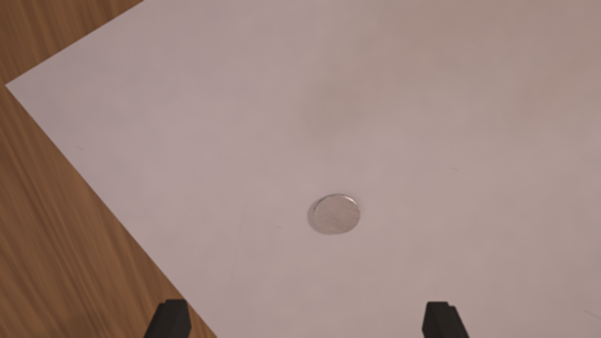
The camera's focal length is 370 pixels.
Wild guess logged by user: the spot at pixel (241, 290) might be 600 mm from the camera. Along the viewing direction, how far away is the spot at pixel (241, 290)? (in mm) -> 211
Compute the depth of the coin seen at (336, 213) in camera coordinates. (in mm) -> 182
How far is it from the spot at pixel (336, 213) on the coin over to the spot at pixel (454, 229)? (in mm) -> 60
